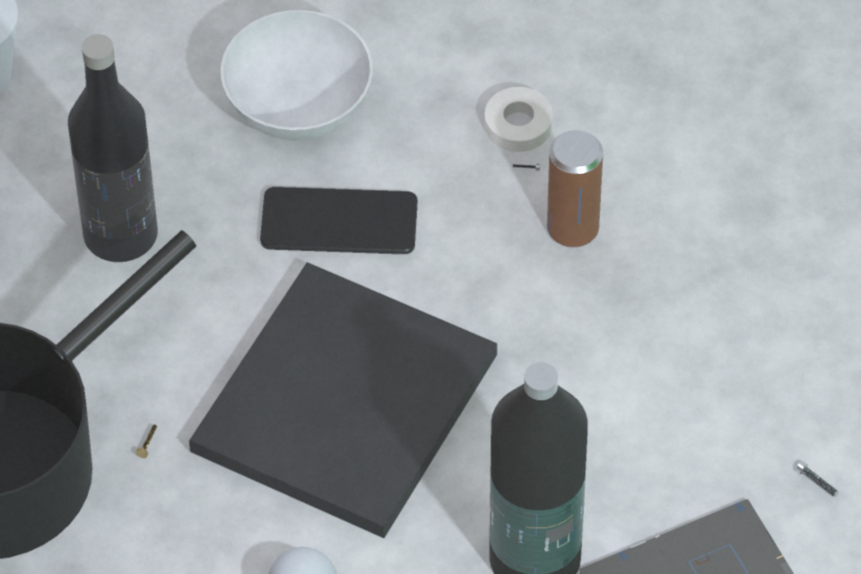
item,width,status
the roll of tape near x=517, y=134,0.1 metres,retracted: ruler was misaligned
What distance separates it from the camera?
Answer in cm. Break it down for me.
Actual size ≈ 6.9 cm
Opposite edges: (484, 119), (552, 119)
Apparent size = 552 − 484 = 68 px
Focal length ≈ 3820 px
Distance = focal length × actual size / apparent size = 3820 × 6.9 / 68 = 387.6 cm
